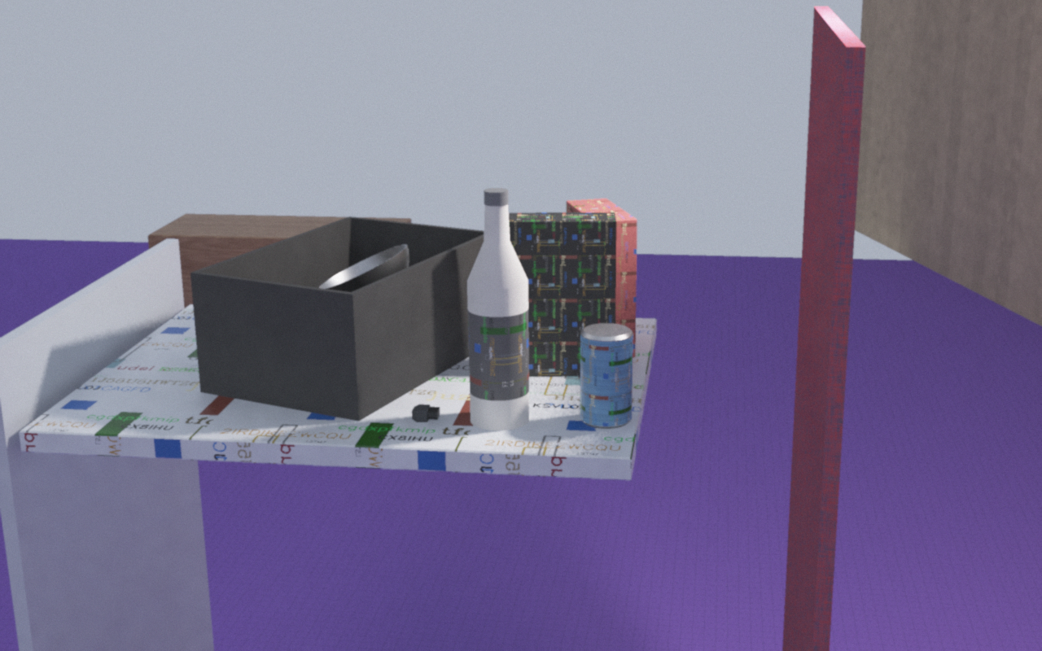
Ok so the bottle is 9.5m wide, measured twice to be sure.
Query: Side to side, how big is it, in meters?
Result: I think there's been a mix-up: it looks like 0.07m, not 9.5m.
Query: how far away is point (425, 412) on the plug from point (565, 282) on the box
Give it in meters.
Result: 0.28m
